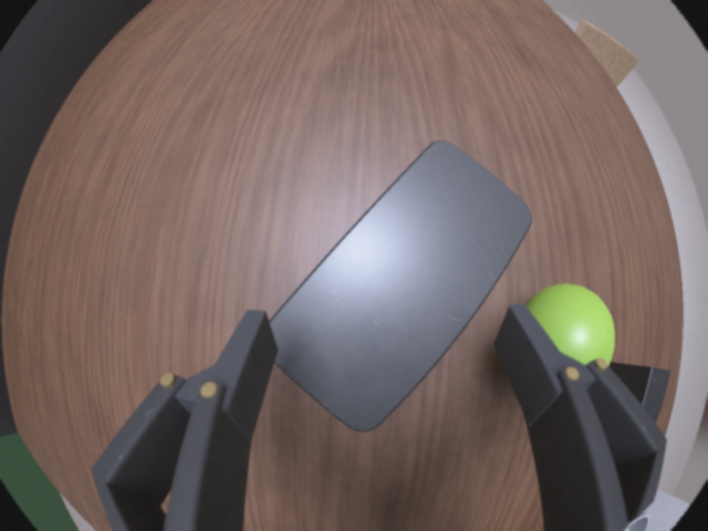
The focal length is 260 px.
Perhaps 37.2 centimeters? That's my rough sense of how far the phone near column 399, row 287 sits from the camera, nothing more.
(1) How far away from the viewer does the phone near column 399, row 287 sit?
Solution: 11.8 centimeters
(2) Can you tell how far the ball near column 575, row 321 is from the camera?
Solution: 7 centimeters
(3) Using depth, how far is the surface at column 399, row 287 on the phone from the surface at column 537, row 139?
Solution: 15.3 centimeters
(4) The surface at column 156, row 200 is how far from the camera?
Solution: 14.6 centimeters
